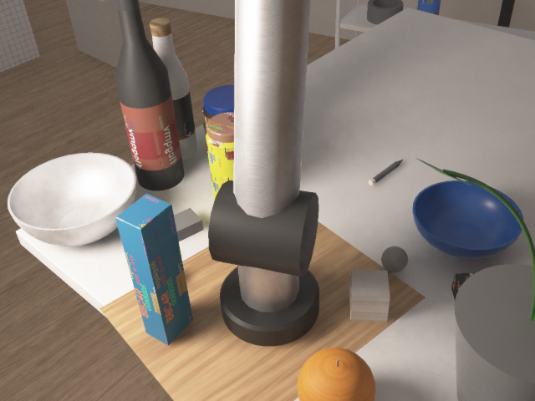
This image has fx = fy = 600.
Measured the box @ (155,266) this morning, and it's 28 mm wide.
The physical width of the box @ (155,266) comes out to 28 mm.
